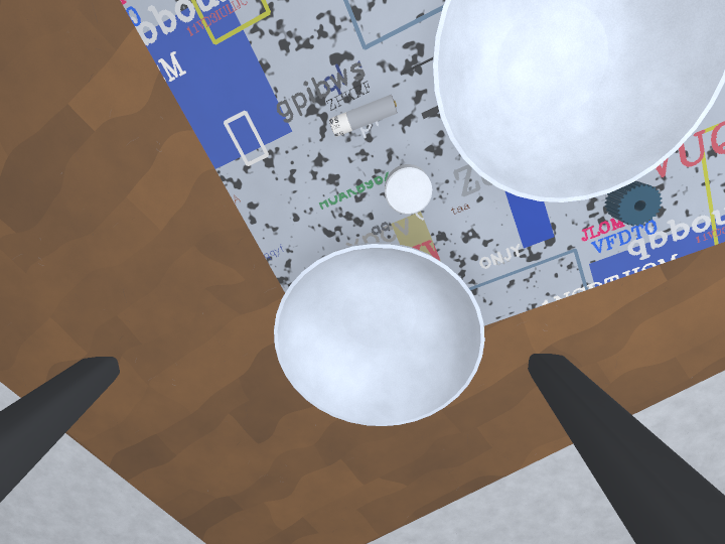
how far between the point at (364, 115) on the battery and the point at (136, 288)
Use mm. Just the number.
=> 264
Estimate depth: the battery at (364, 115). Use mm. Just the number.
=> 310
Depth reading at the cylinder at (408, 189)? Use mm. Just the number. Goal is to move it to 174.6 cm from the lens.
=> 324
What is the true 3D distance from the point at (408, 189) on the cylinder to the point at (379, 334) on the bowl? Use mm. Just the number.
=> 142
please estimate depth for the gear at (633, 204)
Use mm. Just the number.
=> 319
